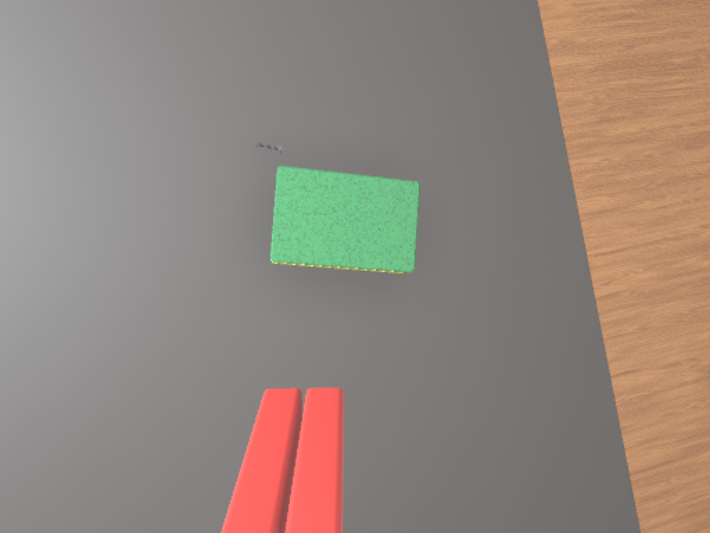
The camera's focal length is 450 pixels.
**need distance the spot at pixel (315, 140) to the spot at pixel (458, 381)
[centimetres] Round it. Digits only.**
20

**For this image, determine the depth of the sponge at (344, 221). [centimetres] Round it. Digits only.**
29

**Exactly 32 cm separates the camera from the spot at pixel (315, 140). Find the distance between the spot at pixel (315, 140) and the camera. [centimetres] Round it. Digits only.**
32

